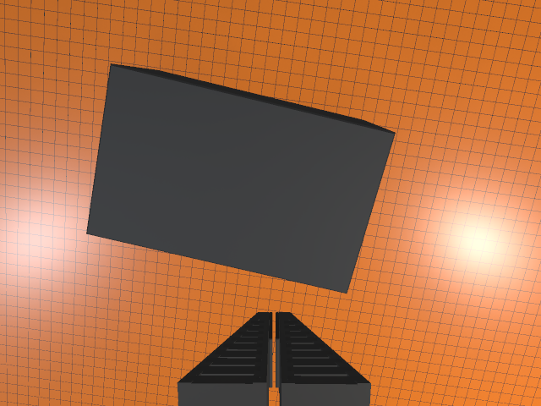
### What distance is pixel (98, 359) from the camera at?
36 cm

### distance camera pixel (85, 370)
36.3 cm

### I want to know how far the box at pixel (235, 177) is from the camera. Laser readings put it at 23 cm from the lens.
23 cm

